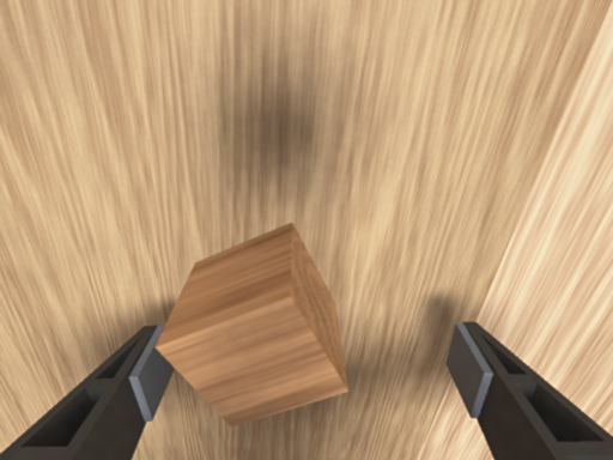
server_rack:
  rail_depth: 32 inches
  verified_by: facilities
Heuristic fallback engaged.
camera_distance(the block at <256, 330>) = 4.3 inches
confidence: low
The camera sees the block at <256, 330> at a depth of 3.2 inches.
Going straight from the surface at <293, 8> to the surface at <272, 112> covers 1 inch.
